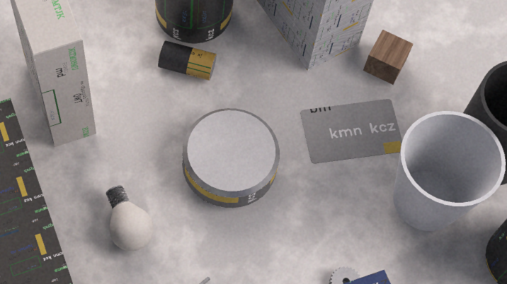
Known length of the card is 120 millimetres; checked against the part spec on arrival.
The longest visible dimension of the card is 120 millimetres.
